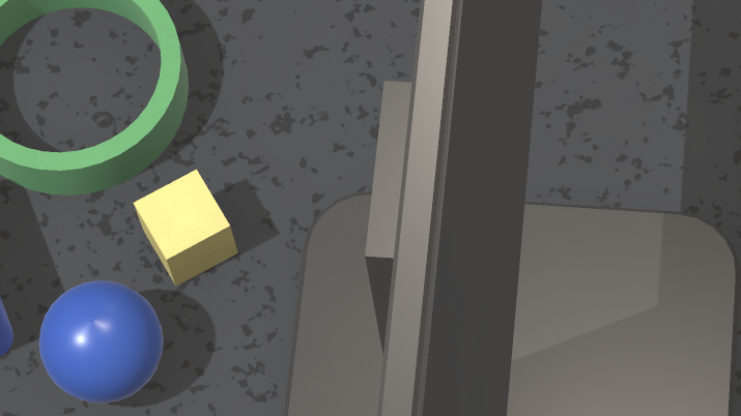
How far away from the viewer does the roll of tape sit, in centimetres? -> about 107 centimetres
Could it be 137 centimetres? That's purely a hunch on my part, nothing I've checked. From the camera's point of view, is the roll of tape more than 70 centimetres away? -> yes
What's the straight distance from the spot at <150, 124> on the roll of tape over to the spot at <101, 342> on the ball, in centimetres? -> about 10 centimetres
